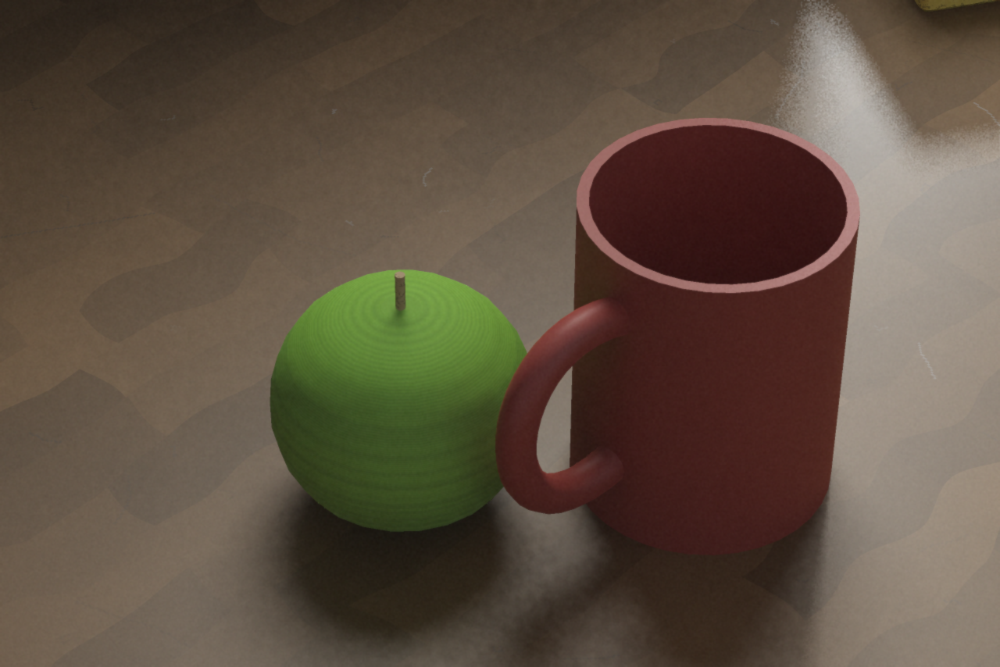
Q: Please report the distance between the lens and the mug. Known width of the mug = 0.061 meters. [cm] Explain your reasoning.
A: True span ≈ 6.1 cm (your figure)
Opposite edges: (574, 295), (841, 374)
Apparent span = √((841 - 574)² + (374 - 295)²) = 278 px
Focal length ≈ 2790 px
Distance from the camera = focal length × true span / apparent span = 2790 × 6.1 / 278 = 61.2 cm
